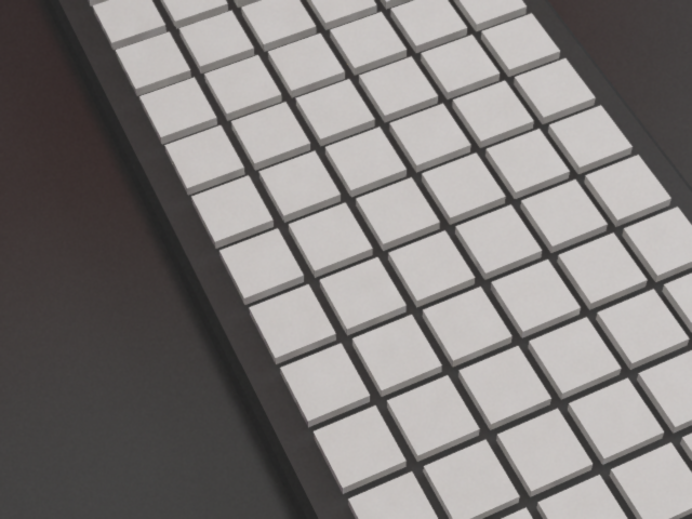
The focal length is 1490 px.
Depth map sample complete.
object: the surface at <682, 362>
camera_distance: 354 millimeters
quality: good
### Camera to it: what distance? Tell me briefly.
Using the given value, 354 millimeters.

